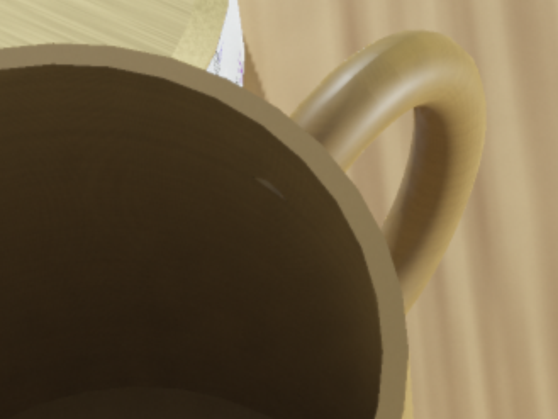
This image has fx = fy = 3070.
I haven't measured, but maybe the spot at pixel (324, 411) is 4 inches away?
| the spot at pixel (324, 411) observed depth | 17 inches |
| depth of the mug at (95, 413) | 18 inches |
